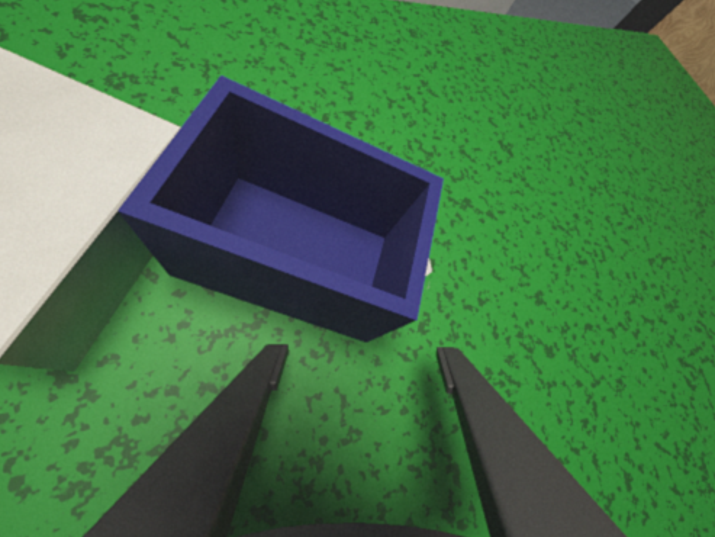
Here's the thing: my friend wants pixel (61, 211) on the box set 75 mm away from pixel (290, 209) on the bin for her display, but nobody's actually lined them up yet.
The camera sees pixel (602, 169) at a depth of 265 mm.
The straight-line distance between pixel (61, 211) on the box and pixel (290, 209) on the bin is 86 mm.
